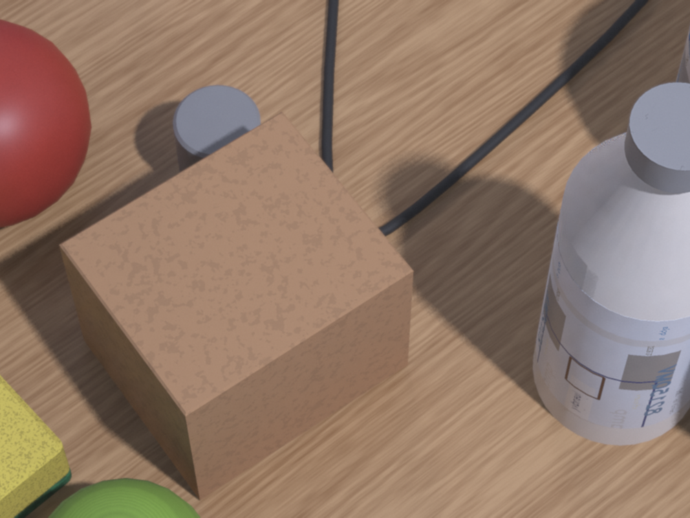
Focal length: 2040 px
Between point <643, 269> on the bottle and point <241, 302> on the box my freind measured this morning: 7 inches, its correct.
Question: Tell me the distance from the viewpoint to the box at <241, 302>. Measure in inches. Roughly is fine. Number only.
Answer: 35

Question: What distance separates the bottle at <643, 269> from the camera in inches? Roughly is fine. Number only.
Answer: 32

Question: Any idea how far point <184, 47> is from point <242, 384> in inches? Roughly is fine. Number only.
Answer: 10

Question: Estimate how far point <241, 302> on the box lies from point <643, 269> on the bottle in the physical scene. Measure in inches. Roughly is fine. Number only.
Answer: 7

